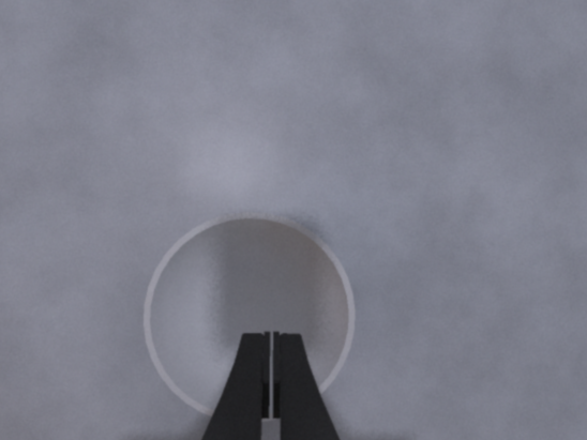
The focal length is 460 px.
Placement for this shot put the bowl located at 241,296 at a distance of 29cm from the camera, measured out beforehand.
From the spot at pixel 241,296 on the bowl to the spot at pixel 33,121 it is 16.8cm.
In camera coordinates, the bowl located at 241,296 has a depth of 29cm.
